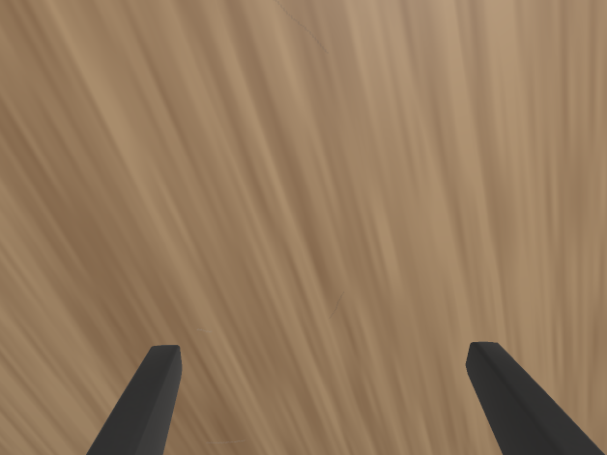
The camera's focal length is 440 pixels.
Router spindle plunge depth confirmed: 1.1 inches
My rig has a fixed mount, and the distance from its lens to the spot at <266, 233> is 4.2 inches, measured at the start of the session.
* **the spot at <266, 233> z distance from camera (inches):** 4.2
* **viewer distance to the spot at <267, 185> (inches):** 4
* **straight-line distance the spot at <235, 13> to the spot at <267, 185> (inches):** 1.4
